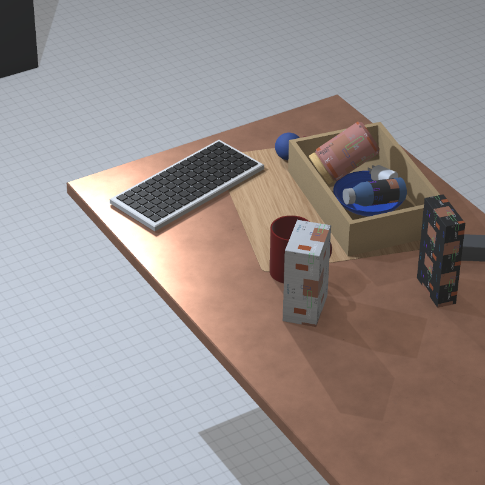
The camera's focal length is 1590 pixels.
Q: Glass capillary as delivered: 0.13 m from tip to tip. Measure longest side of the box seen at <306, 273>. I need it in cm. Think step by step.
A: Depth ≈ 280.8 cm
Edge pixels: (303, 324), (309, 222)
Apparent span = √((309 - 303)² + (324 - 222)²) = 102 px
Real span = depth · apparent span / focal length = 280.8 · 102 / 1590 = 18.0 cm
